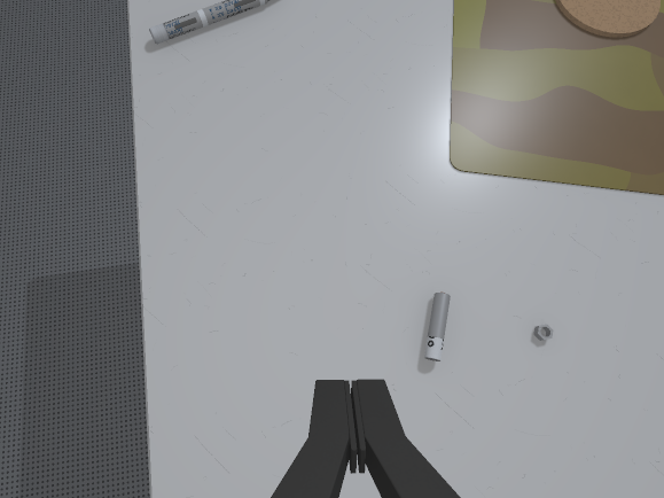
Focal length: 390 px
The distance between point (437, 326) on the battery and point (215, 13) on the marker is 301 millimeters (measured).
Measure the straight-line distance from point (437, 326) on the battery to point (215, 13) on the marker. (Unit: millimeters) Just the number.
301
